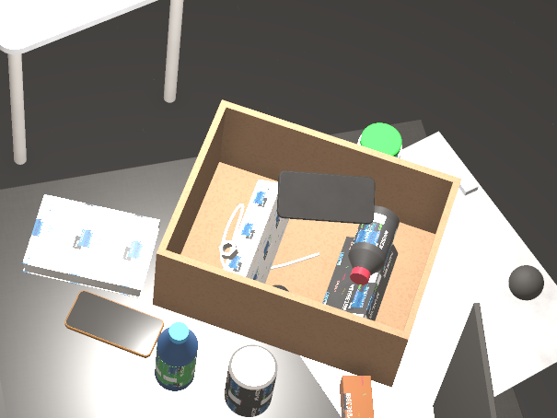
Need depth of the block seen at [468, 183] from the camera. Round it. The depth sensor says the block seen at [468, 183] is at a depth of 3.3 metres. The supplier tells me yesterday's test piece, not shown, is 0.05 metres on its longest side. 3.3 metres from the camera.
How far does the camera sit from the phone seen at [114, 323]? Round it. That's 3.1 metres.
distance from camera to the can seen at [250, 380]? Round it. That's 3 metres.
